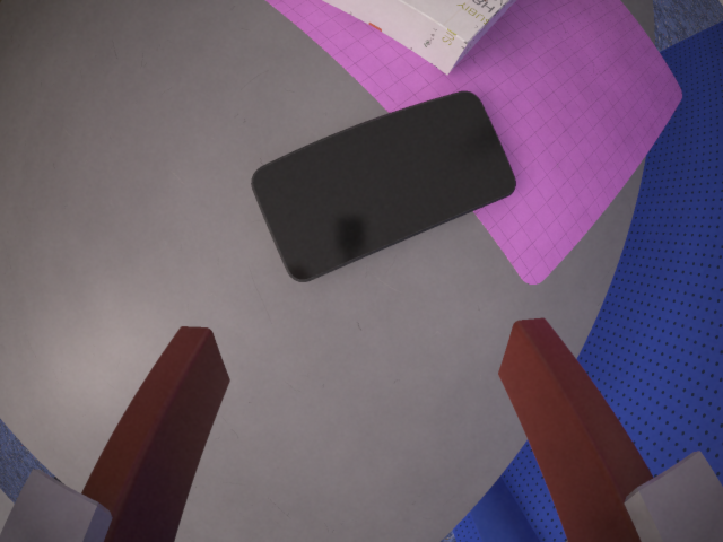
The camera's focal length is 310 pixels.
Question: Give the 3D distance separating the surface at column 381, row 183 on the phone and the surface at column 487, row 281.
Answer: about 9.3 centimeters

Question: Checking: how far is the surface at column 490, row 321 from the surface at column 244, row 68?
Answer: about 24.1 centimeters

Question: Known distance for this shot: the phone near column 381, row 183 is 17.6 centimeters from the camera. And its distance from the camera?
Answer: 17.6 centimeters

